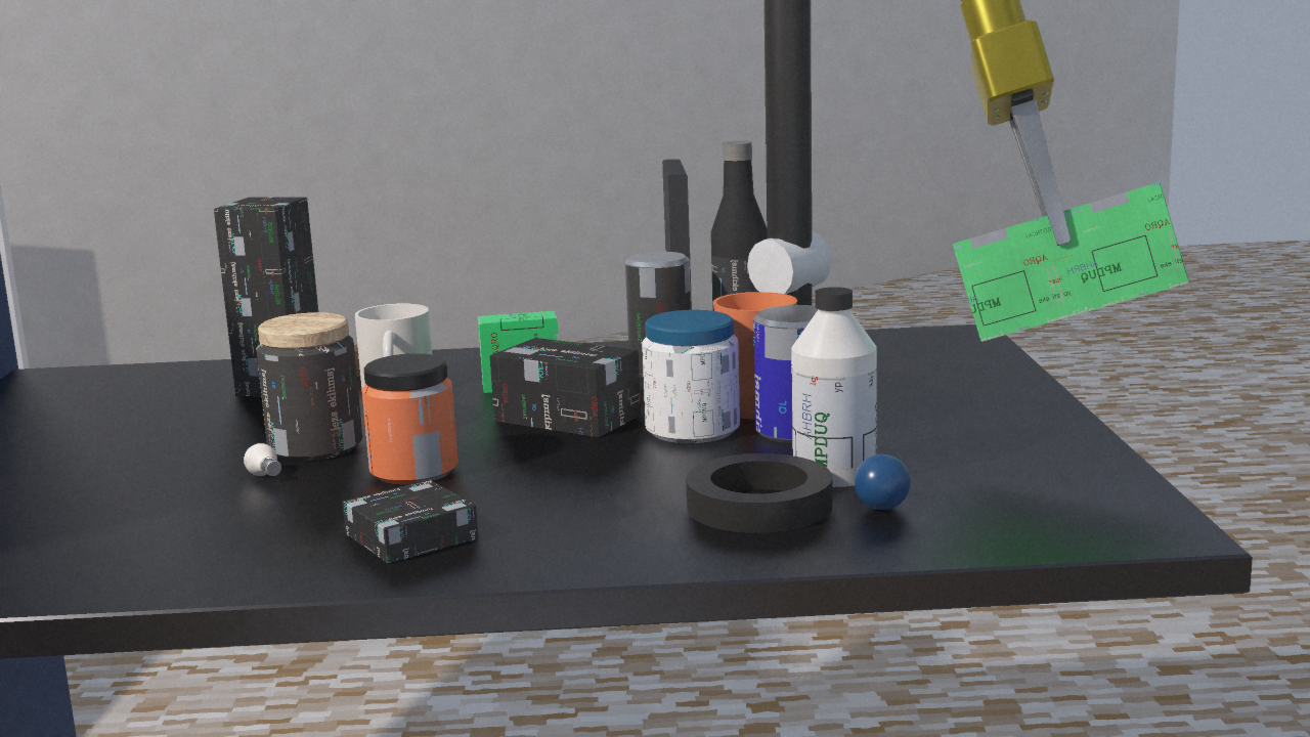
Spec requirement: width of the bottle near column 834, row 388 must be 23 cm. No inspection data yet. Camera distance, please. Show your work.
Real span ≈ 6.7 cm
Edge pixels: (792, 386), (876, 386)
Span in the image = 876 - 792 = 84 px
Focal length ≈ 1490 px
Distance = focal length * real span / span in the image = 1490 * 6.7 / 84 = 118.8 cm
